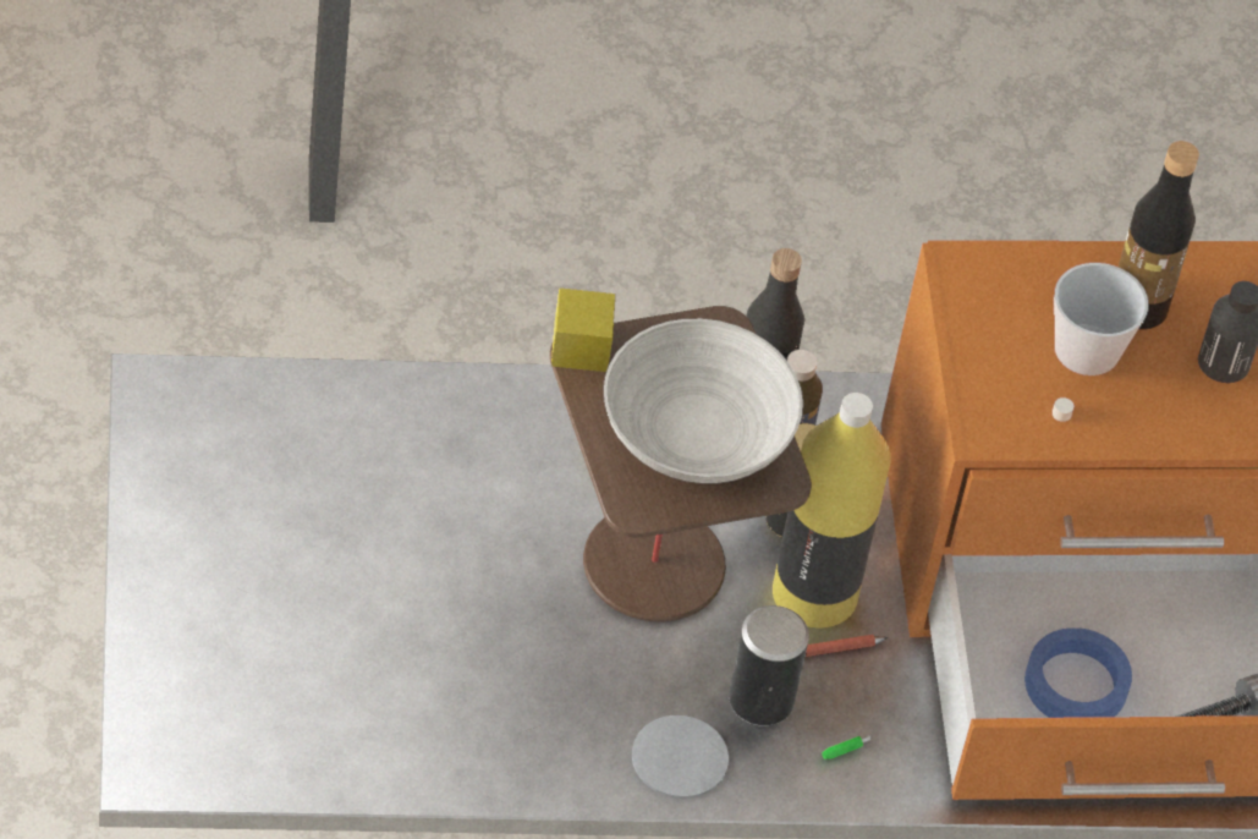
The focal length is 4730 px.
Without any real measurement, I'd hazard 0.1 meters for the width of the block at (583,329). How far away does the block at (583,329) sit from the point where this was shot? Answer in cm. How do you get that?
Real span: about 5.6 cm
Edge pixels: (554, 326), (611, 332)
Apparent span = sqrt((611 - 554)^2 + (332 - 326)^2) = 57 px
Distance from the camera = focal length * real span / apparent span = 4730 * 5.6 / 57 = 464.7 cm
